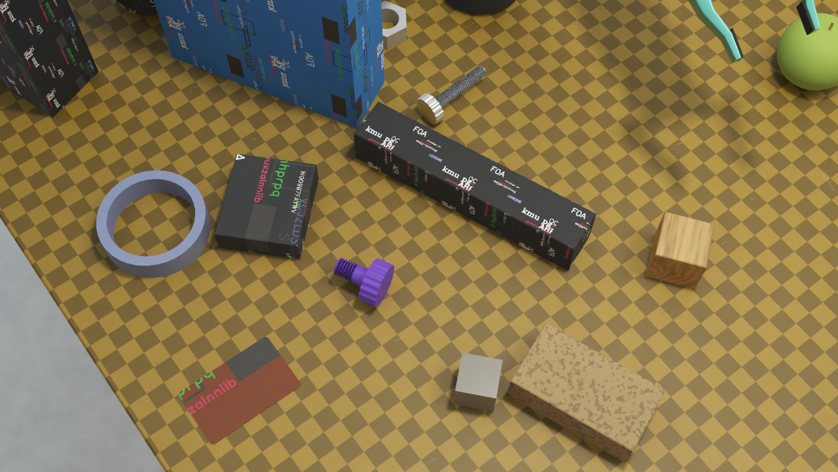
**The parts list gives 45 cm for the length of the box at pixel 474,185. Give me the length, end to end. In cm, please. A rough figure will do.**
45 cm

